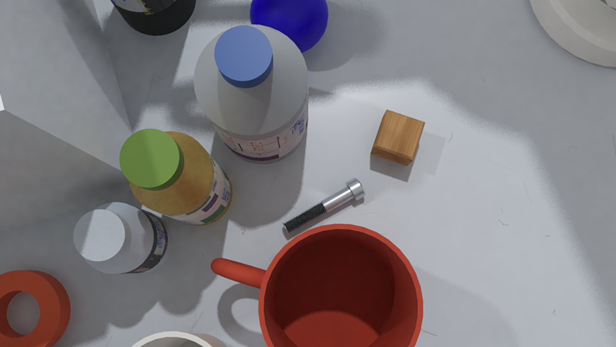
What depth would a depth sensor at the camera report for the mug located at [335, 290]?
Approximately 444 millimeters.

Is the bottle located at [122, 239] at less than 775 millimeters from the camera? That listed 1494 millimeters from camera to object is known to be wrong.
Yep.

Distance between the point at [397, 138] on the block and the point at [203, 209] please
I get 145 millimeters.

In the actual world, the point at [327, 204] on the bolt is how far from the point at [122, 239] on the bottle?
About 149 millimeters, straight-line.

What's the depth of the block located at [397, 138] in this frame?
I'd estimate 435 millimeters.

